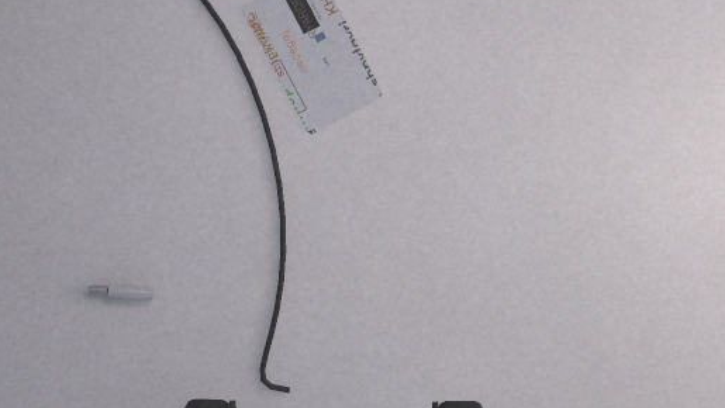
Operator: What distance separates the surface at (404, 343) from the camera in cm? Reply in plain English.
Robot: Measured from the camera, the surface at (404, 343) is 41.6 cm away.
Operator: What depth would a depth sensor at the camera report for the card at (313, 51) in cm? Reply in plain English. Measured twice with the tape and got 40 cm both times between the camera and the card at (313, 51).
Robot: Relative to the camera, the card at (313, 51) sits at a depth of 40 cm.
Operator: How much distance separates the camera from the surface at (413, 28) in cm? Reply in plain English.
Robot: The distance between the lens and the surface at (413, 28) is 41.7 cm.
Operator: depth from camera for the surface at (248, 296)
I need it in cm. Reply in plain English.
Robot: The surface at (248, 296) is at a depth of 39.4 cm.
